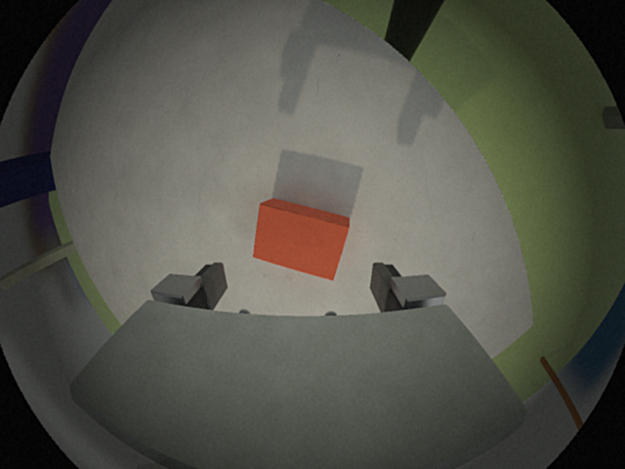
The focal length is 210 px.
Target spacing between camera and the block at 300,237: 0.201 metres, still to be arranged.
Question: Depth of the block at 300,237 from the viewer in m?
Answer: 0.168 metres

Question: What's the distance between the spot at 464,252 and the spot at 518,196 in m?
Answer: 1.083 metres

